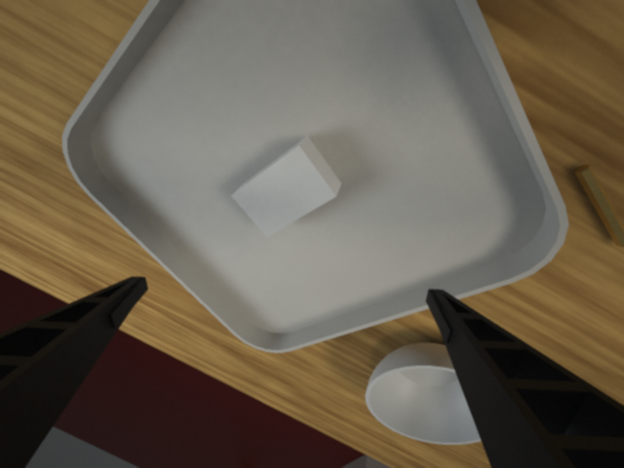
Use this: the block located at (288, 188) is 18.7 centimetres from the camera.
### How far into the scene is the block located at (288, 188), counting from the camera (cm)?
It's 18.7 centimetres, as stated.

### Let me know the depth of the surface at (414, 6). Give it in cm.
That's 14.3 centimetres.

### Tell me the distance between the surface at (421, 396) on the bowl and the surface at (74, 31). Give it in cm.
I get 37.6 centimetres.

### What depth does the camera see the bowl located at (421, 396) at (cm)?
The camera is 28.2 centimetres from the bowl located at (421, 396).

